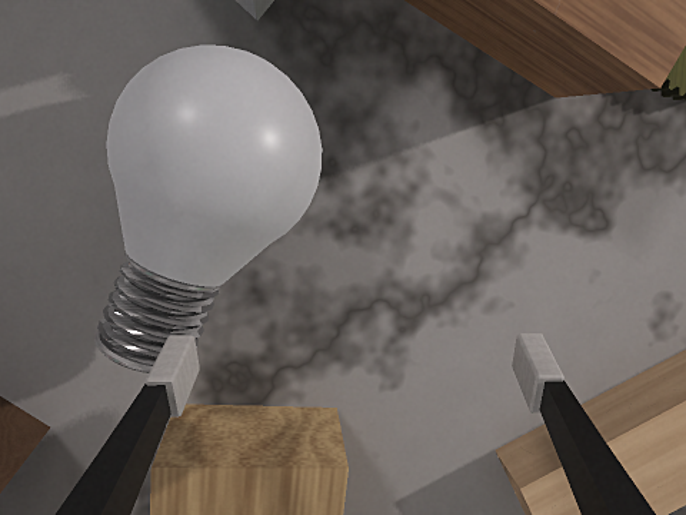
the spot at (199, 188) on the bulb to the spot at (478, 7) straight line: 8.3 centimetres.
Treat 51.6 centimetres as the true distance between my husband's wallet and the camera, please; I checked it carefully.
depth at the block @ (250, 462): 15.6 centimetres.
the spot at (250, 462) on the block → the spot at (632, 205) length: 15.1 centimetres.
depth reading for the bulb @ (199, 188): 11.8 centimetres.
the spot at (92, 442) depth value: 18.4 centimetres.
